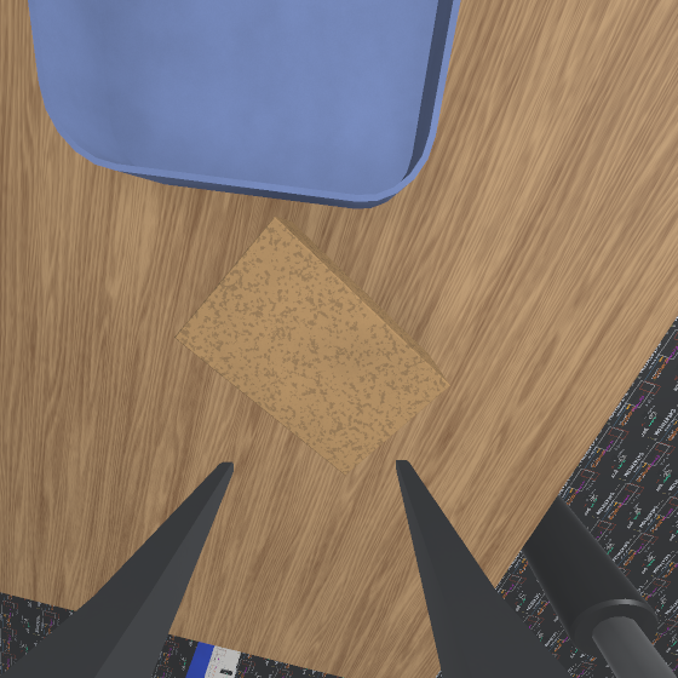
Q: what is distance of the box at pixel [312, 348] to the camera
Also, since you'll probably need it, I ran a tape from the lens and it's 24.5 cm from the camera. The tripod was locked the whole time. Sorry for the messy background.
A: From what you told me, 24.5 cm.
